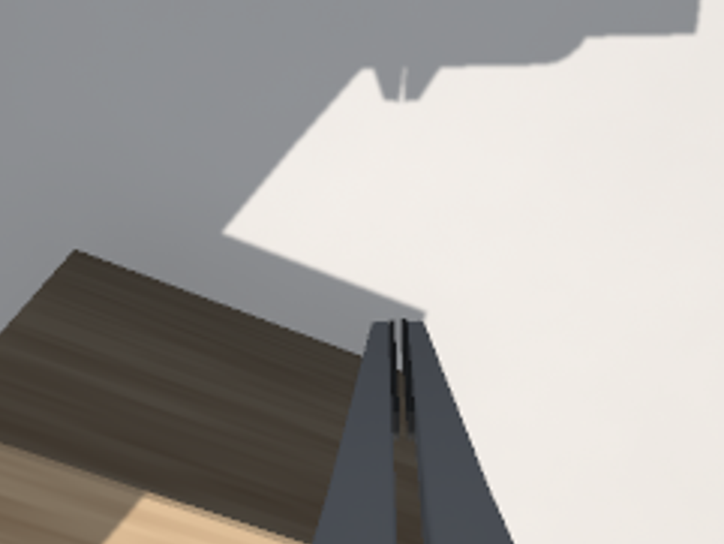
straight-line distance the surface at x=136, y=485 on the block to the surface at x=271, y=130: 8.8 centimeters
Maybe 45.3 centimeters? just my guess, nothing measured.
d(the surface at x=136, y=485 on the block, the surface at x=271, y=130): 8.8 centimeters
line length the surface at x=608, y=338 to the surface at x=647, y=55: 8.2 centimeters
